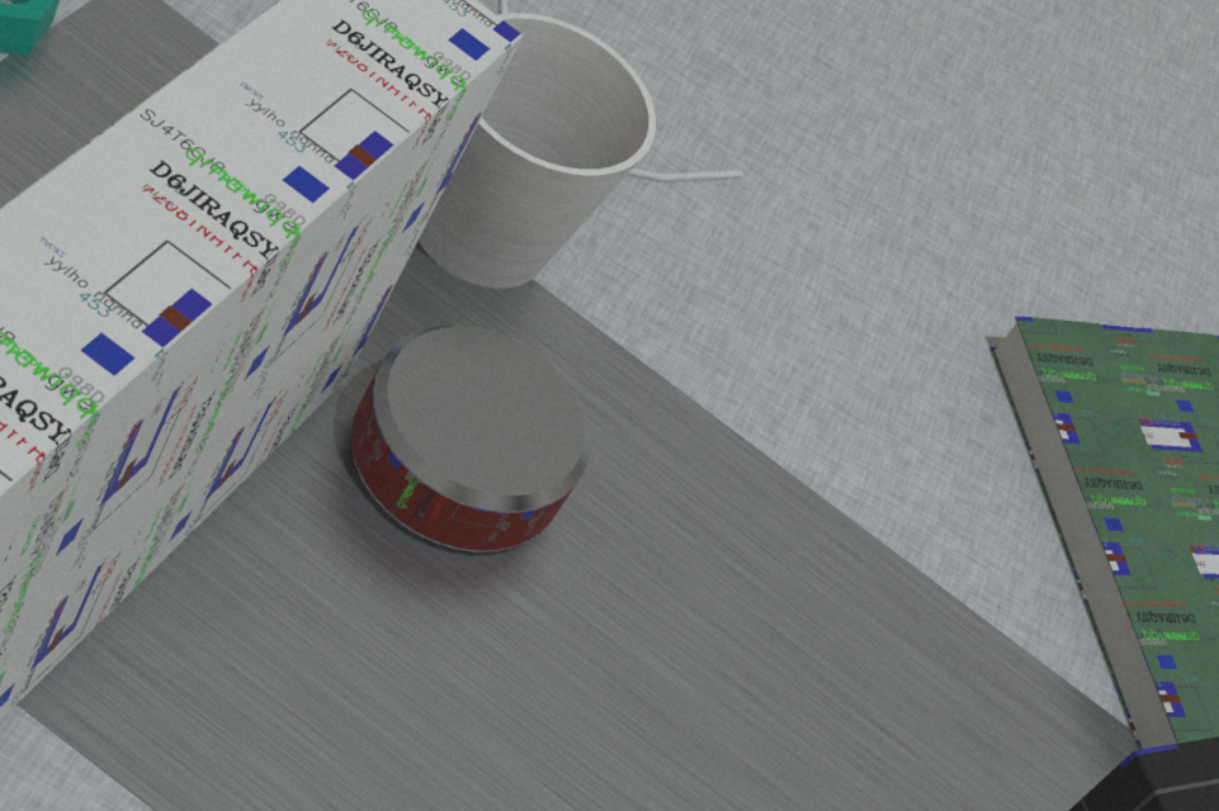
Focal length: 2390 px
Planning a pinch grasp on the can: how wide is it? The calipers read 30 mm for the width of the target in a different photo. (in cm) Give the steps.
Distance: about 87.2 cm
Endpoints: (372, 377), (565, 499)
Apparent span = sqrt((565 - 372)^2 + (499 - 377)^2) = 228 px
Real span = distance * apparent span / focal length = 87.2 * 228 / 2390 = 8.3 cm
